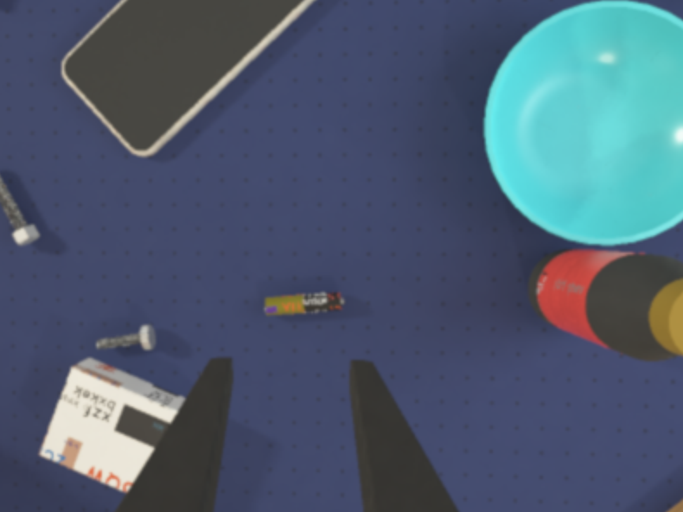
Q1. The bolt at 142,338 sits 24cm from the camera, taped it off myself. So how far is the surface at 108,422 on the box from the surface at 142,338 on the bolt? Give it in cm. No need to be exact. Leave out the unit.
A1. 4

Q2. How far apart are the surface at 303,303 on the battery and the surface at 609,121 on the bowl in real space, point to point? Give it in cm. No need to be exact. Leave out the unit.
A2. 14

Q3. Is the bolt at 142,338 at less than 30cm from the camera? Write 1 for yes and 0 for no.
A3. 1

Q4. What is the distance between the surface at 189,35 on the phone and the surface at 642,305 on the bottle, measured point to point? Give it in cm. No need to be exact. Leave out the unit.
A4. 19

